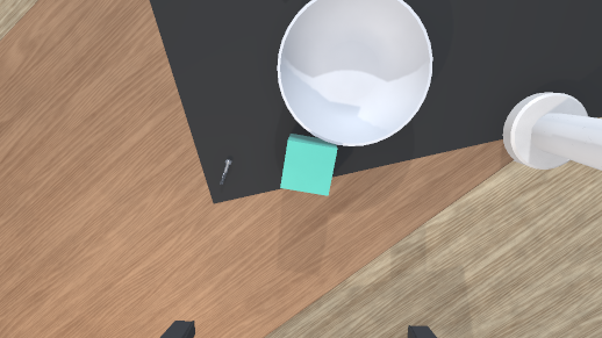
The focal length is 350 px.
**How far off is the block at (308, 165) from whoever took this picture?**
384 millimetres

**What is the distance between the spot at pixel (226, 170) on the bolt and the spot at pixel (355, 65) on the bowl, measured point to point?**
200 millimetres

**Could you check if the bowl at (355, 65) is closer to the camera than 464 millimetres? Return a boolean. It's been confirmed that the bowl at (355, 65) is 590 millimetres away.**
false

